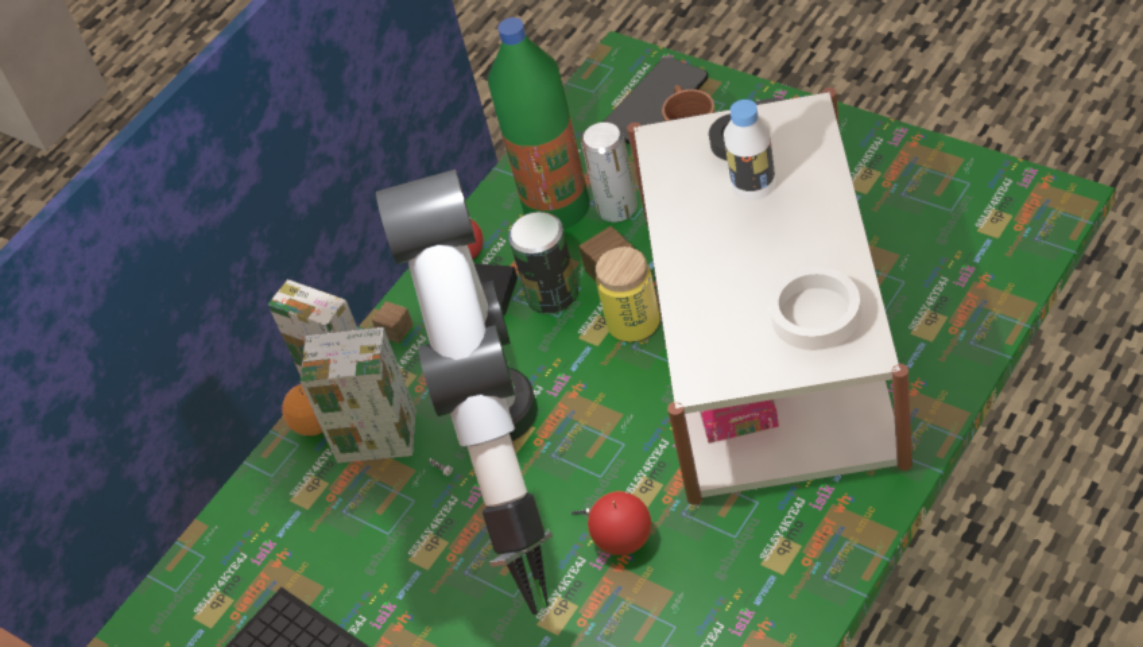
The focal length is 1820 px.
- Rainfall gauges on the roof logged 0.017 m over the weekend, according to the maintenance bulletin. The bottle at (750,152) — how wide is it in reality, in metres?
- 0.05 m
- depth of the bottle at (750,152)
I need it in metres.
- 2.02 m
